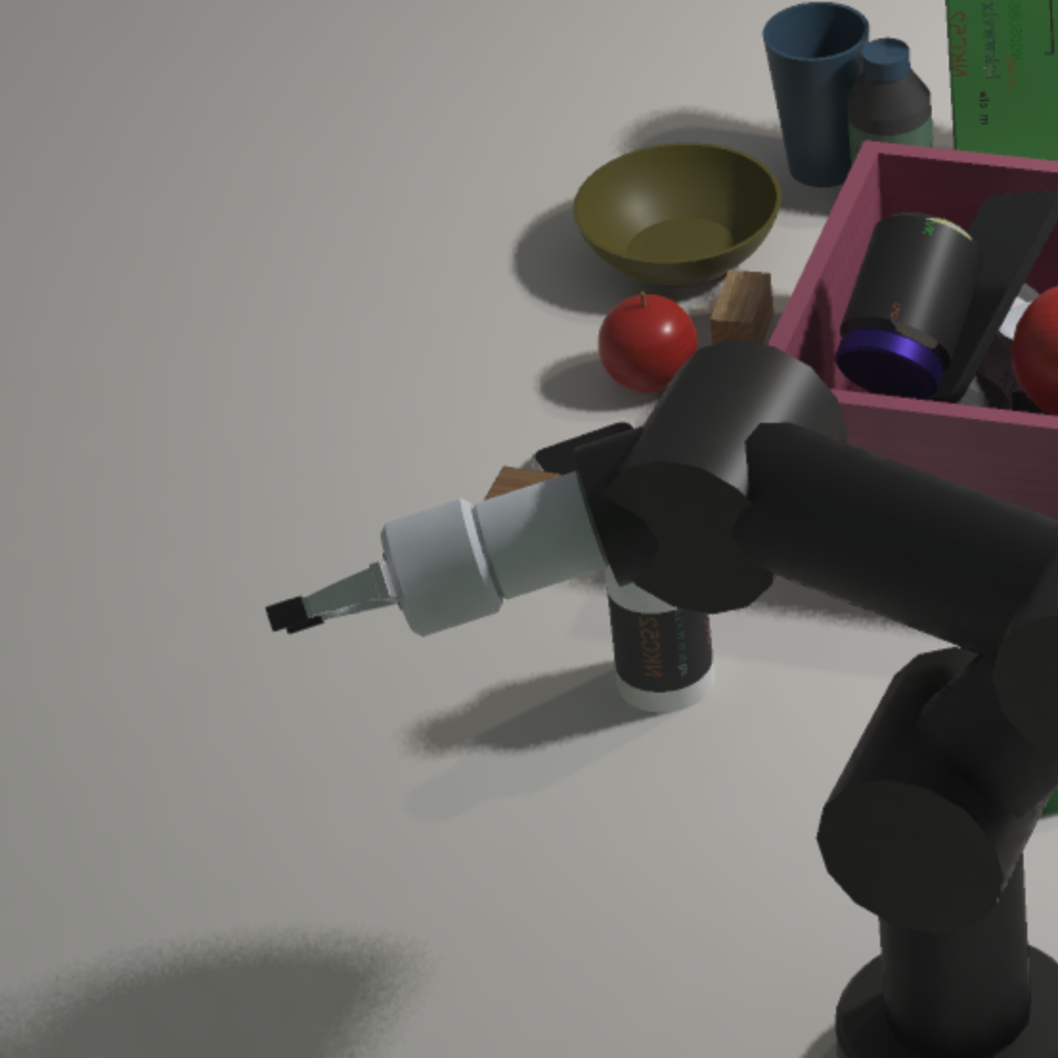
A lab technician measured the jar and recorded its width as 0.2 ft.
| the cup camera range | 10.9 ft |
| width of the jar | 0.2 ft |
